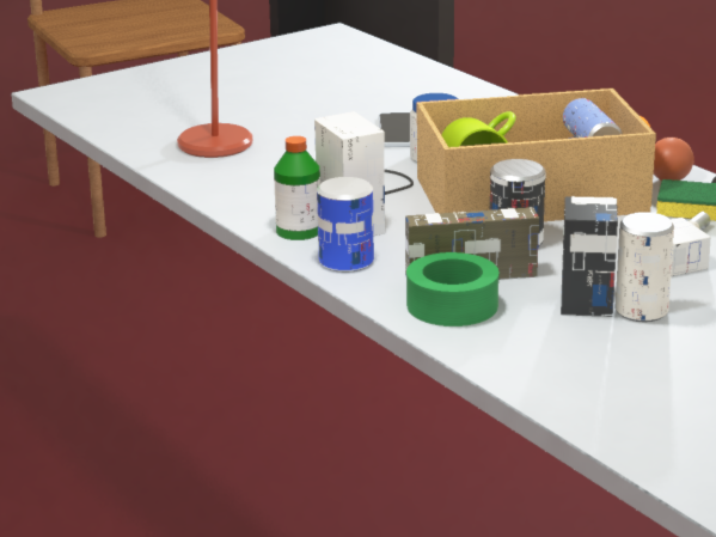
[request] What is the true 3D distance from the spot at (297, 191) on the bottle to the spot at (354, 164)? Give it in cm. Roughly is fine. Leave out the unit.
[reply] 9
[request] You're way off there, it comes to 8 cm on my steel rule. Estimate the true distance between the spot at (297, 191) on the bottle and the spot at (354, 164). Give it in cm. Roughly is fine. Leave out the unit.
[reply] 8
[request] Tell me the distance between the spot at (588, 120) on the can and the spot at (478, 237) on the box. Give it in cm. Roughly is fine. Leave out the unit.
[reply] 30
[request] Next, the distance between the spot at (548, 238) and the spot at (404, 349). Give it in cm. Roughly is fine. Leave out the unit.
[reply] 33
